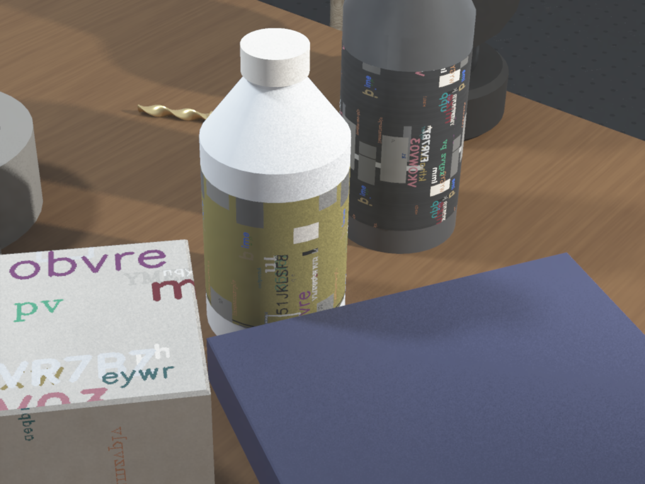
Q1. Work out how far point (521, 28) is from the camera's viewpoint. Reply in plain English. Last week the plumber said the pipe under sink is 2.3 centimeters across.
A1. 295.1 centimeters from the camera.

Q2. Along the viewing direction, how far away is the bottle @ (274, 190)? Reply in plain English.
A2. Maybe 54.8 centimeters.

